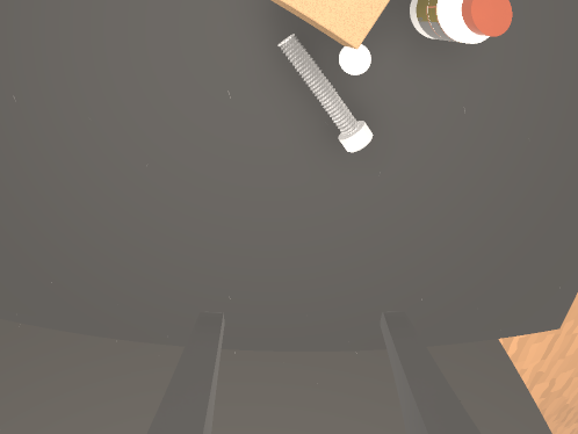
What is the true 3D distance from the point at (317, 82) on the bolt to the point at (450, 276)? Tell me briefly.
I get 24.6 centimetres.
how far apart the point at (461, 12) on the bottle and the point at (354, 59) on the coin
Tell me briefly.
Just about 10 centimetres.
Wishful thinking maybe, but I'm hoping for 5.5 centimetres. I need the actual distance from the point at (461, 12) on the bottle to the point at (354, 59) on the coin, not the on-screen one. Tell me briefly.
~10 centimetres
